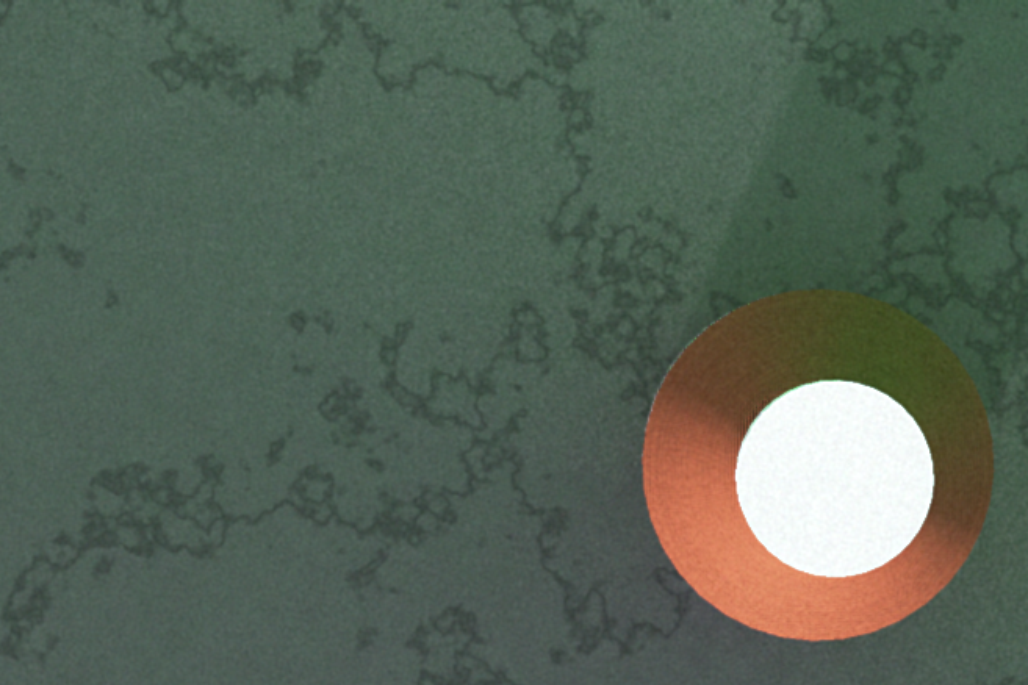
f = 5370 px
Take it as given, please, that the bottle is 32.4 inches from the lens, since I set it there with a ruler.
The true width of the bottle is 2.3 inches.
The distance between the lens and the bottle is 32.4 inches.
